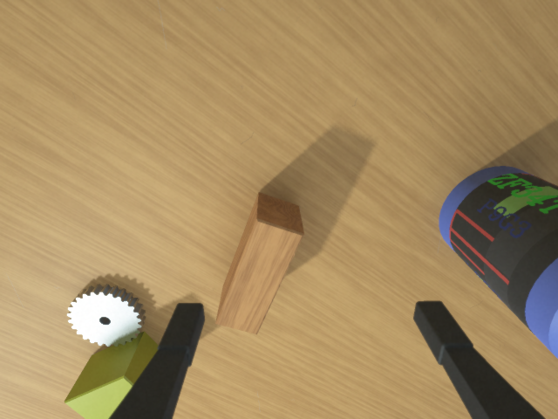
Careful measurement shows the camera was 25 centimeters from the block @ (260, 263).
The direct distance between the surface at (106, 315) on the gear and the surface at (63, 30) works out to 24.9 centimeters.
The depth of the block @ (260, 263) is 25 centimeters.
